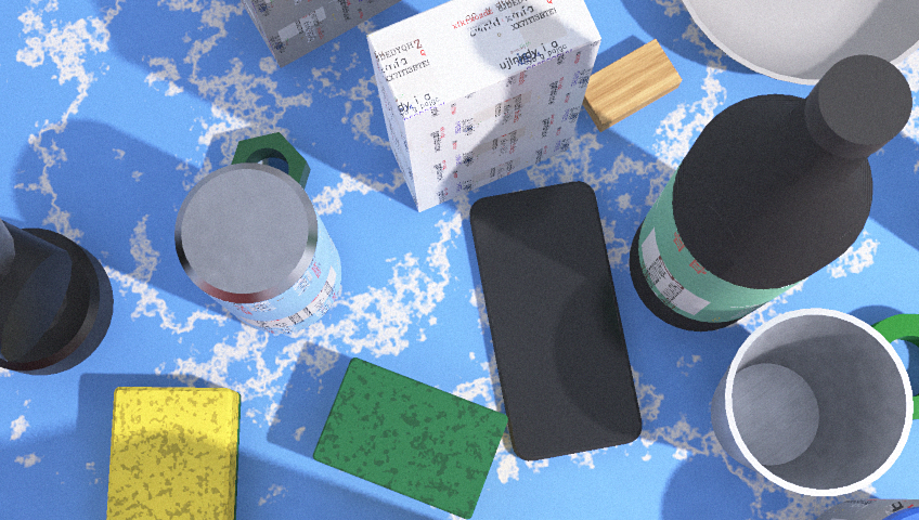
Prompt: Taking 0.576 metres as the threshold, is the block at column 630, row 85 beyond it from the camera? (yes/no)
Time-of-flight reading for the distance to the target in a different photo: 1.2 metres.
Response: yes

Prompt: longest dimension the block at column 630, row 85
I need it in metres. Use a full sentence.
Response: The span of the block at column 630, row 85 along its longest direction is 0.054 metres.

